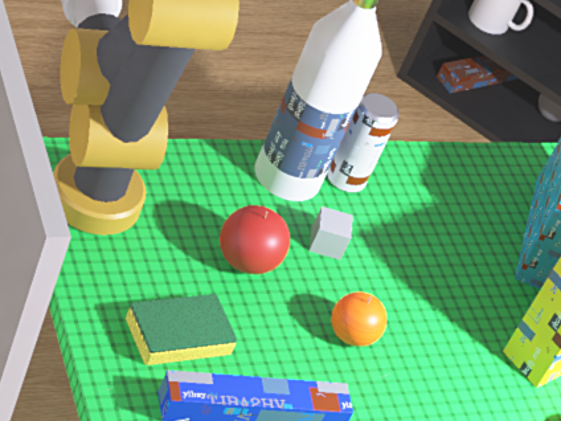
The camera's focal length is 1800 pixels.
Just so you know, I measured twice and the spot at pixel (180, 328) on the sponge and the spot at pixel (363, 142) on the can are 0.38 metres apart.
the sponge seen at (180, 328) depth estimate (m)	2.03
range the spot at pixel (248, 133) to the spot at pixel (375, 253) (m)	1.06
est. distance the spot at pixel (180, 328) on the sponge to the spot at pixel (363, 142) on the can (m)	0.38
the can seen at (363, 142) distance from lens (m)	2.25
